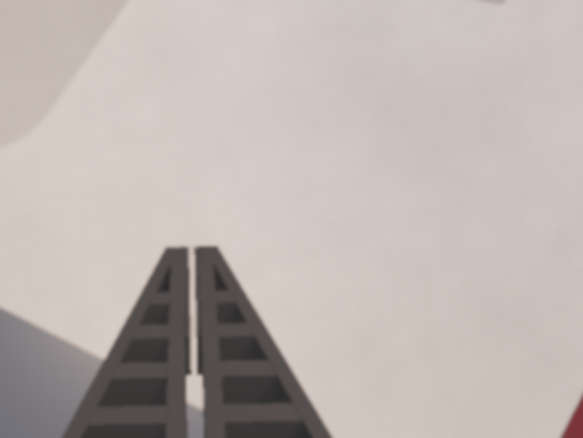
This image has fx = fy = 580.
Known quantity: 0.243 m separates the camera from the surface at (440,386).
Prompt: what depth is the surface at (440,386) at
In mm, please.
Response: 243 millimeters

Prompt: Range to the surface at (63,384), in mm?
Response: Approx. 1001 millimeters

